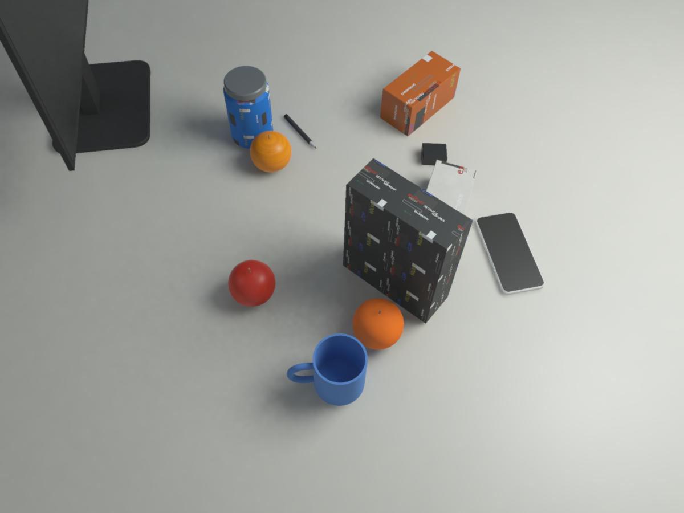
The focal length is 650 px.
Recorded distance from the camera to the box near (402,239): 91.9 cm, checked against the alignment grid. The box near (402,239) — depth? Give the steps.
Distance: about 91.9 cm (given)
There's nothing to calculate: the depth is 91.9 cm.
